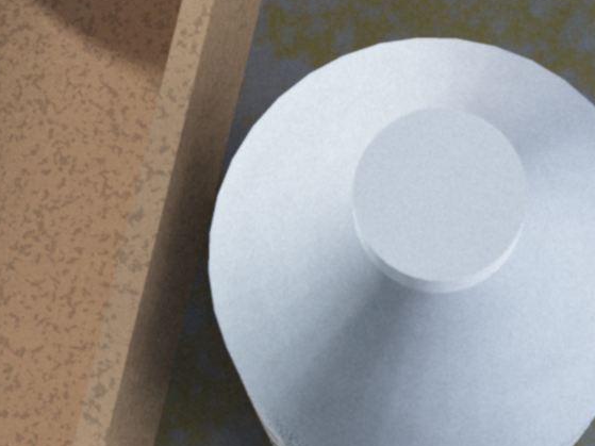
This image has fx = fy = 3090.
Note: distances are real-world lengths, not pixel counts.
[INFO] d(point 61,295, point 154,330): 0.08 m.
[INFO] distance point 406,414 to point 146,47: 0.29 m.
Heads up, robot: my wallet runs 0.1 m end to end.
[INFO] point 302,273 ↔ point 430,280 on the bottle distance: 0.05 m.
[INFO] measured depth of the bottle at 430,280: 0.52 m.
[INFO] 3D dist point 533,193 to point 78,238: 0.3 m.
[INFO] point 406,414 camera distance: 0.58 m.
